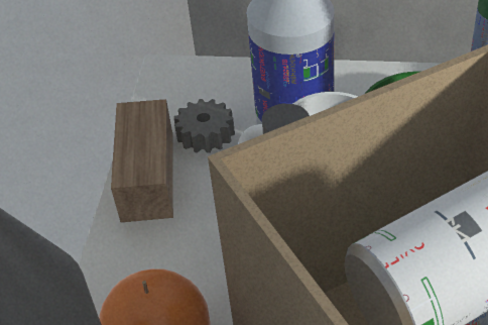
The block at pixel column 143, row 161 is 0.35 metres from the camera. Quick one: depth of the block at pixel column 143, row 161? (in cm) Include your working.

Depth ≈ 35.0 cm (your figure)
No estimate is needed, so the answer is 35.0 cm.
